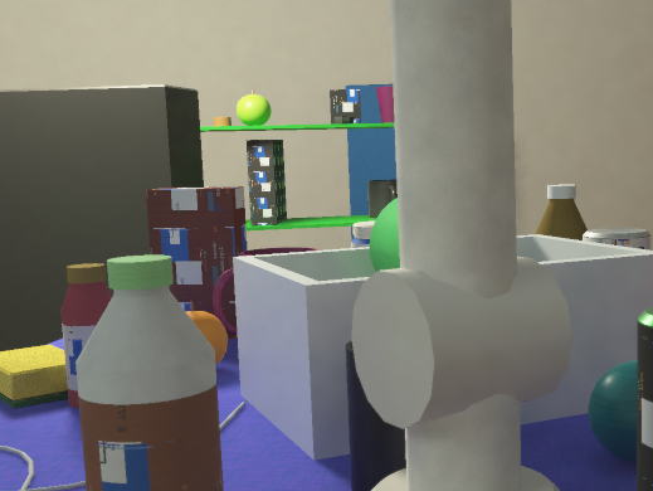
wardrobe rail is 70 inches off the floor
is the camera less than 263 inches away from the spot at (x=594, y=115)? Yes.
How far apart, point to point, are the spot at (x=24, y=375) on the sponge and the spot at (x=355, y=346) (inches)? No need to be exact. Estimated: 18 inches.
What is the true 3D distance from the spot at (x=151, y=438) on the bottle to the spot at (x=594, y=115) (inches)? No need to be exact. Straight line: 157 inches.
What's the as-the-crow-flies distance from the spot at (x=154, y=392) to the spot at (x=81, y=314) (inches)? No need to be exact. roughly 15 inches
